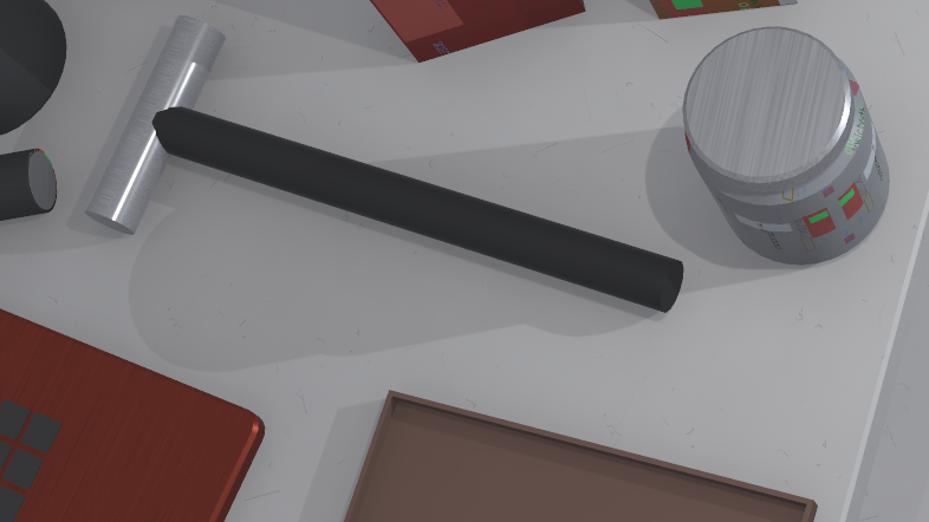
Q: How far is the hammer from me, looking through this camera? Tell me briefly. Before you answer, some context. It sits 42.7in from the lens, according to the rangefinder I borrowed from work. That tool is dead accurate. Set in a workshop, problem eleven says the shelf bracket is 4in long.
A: It's 42.7in away.
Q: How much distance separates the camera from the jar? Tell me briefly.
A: 37.2in from the camera.
